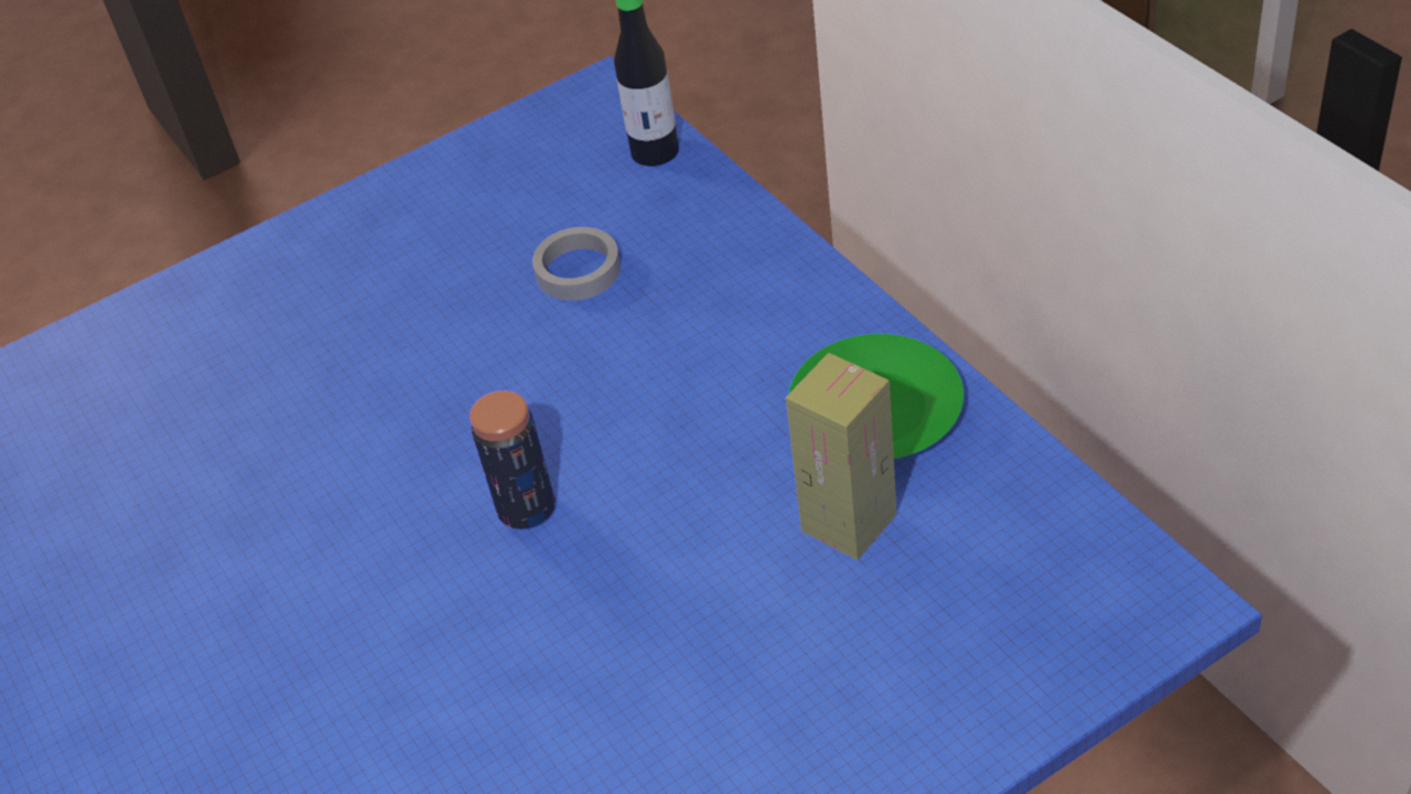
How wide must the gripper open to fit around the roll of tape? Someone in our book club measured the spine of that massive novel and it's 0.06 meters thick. 0.09 meters
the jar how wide 0.06 meters
